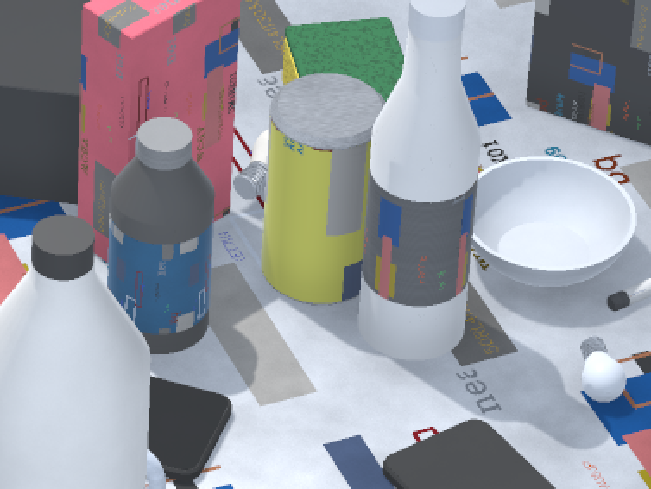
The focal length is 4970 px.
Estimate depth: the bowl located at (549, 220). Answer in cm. Roughly 288 centimeters.
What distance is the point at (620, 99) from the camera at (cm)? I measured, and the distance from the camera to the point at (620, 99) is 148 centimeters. 148 centimeters.
